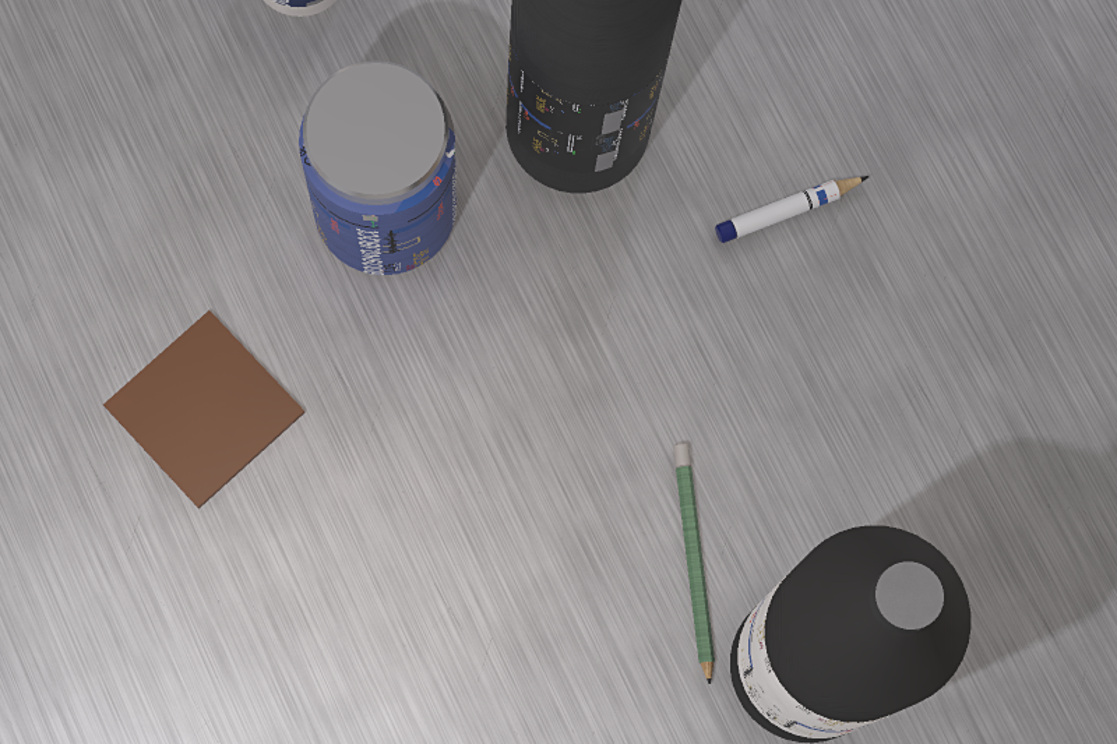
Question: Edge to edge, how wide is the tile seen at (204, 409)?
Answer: Roughly 0.083 m.

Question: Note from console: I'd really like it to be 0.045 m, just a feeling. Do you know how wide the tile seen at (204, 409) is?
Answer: Approximately 0.083 m.

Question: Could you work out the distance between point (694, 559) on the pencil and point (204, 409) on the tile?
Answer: That's roughly 0.299 m.

